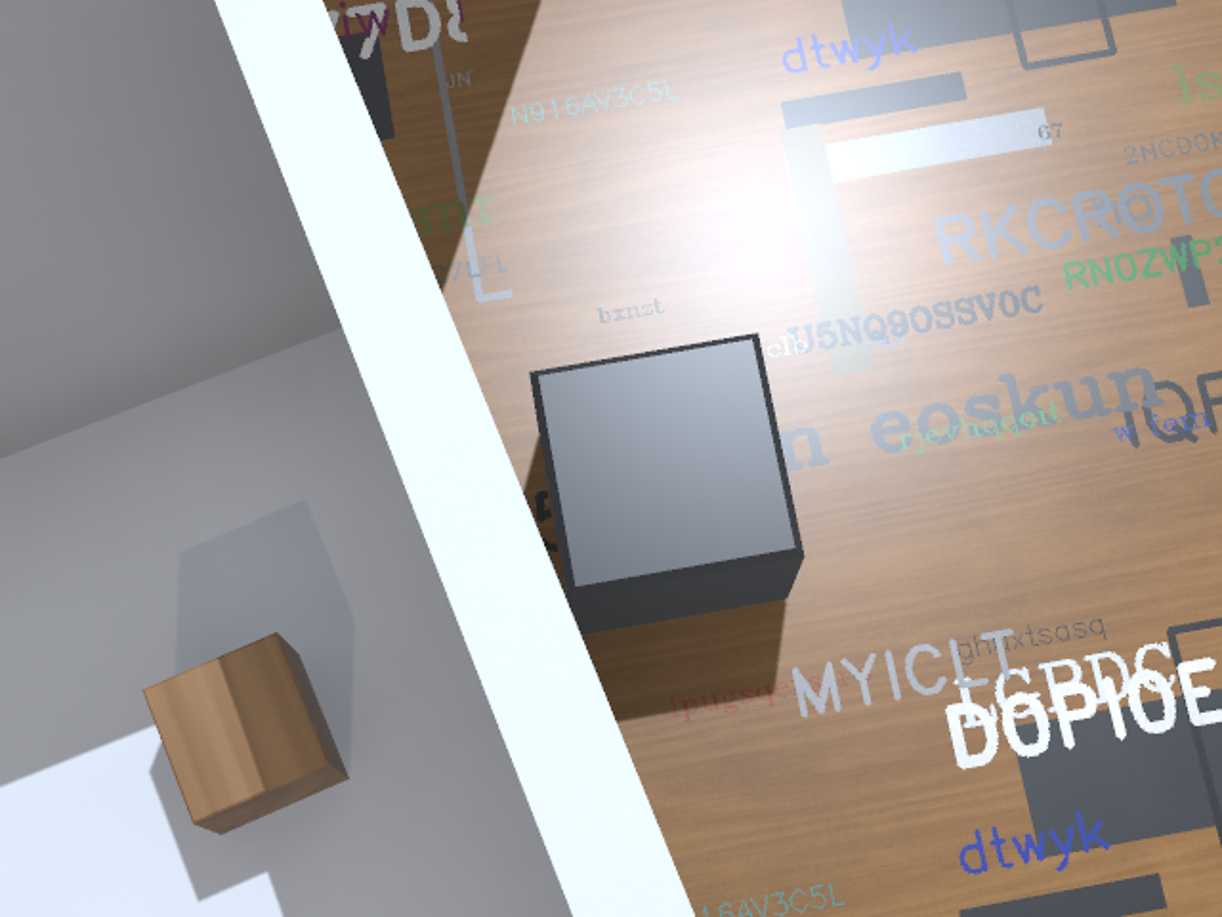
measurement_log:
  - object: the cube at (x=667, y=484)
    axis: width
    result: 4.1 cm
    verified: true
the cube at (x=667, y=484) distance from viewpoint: 34.6 cm
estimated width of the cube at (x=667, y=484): 4.1 cm
